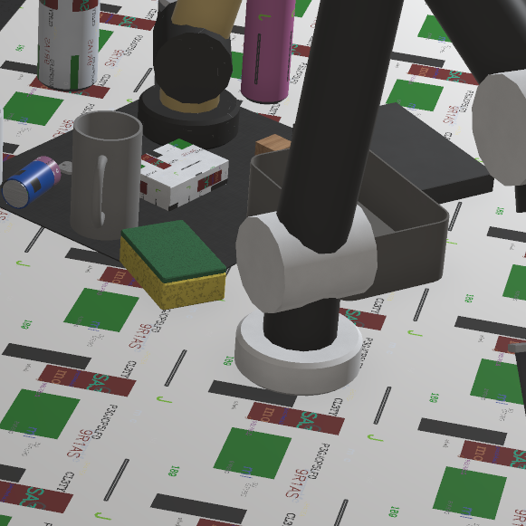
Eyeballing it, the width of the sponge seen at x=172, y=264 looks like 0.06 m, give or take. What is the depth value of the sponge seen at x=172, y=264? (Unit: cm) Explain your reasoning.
Actual span ≈ 8.7 cm
Edges: (129, 272), (216, 257)
Span in pixels = √((216 - 129)² + (272 - 257)²) = 88 px
Focal length ≈ 2630 px
Depth = focal length × actual span / span in pixels = 2630 × 8.7 / 88 = 260.0 cm
